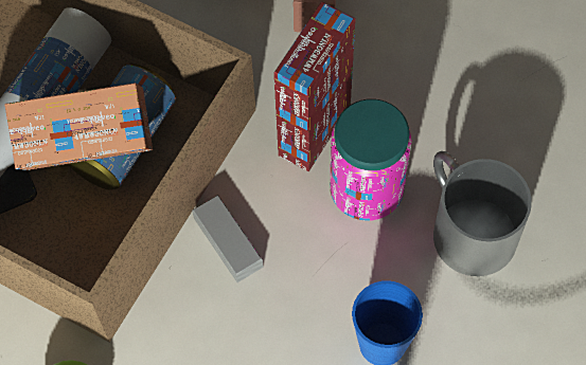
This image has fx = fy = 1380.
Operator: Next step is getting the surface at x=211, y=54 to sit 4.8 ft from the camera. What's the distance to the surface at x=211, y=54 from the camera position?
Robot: 4.6 ft.
